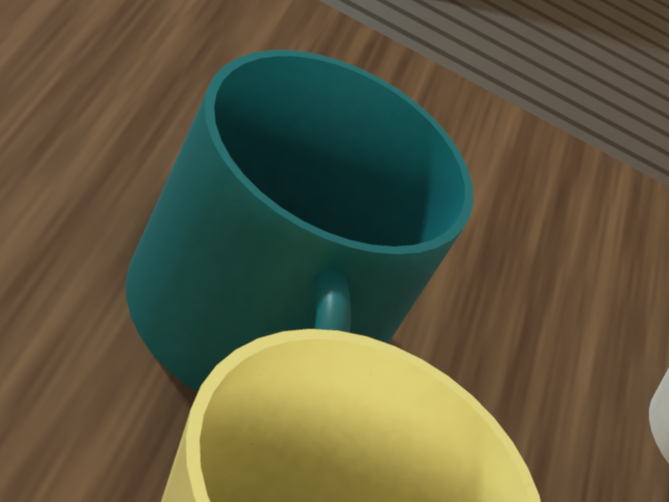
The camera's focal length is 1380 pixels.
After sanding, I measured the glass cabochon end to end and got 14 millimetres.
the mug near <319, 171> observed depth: 483 millimetres
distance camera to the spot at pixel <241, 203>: 394 millimetres
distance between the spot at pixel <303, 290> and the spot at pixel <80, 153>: 131 millimetres
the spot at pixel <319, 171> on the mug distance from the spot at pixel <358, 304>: 85 millimetres
